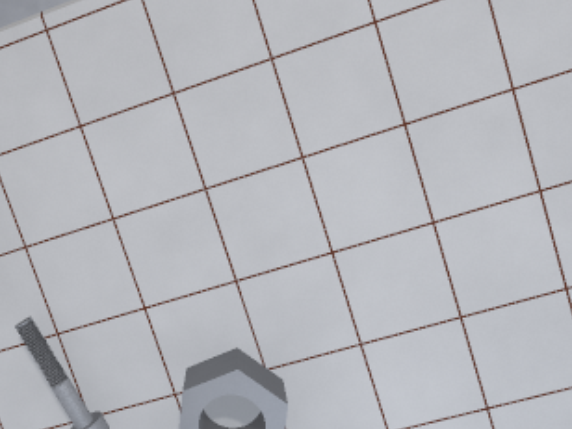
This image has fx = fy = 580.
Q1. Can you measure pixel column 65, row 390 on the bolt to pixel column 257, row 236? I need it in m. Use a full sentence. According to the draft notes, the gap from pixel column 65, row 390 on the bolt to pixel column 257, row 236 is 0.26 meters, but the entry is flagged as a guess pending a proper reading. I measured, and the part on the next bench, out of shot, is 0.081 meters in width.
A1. Pixel column 65, row 390 on the bolt and pixel column 257, row 236 are 0.097 meters apart.

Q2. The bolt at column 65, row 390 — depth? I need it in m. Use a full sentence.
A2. The distance between the lens and the bolt at column 65, row 390 is 0.218 meters.

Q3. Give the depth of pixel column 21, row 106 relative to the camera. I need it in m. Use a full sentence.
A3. Measured from the camera, pixel column 21, row 106 is 0.209 meters away.

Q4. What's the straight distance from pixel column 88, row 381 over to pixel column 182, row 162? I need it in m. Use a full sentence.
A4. Between pixel column 88, row 381 and pixel column 182, row 162, the distance is 0.099 meters.

